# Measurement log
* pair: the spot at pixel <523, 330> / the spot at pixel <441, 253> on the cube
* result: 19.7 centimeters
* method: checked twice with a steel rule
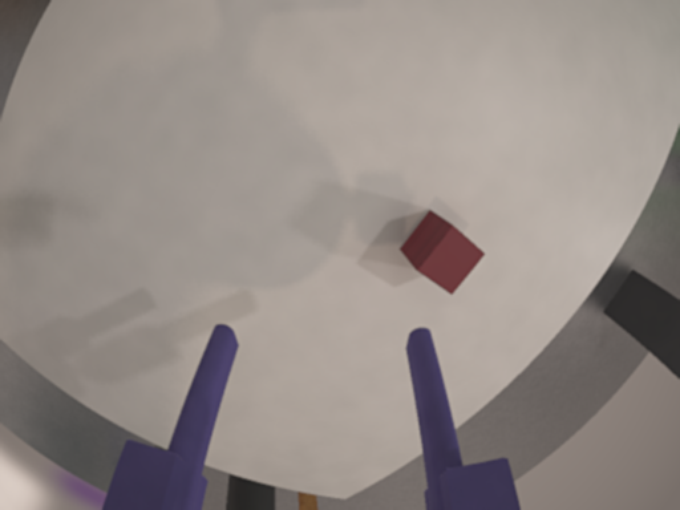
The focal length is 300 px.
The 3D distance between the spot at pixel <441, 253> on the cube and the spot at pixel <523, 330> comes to 19.7 centimeters.
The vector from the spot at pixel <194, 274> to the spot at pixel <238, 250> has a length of 4.4 centimeters.
